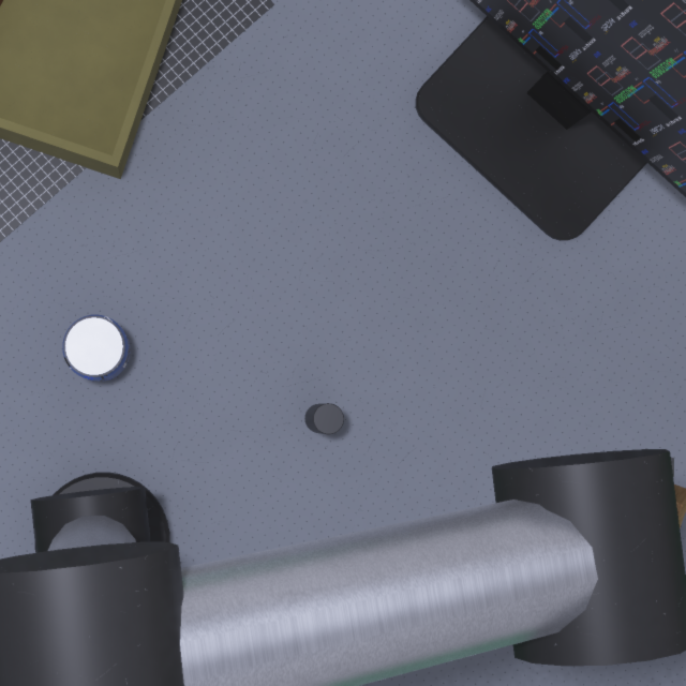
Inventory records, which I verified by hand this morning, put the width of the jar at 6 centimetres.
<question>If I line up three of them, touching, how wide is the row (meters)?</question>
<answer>0.18 metres.</answer>
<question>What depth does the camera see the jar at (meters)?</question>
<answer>1.29 metres.</answer>
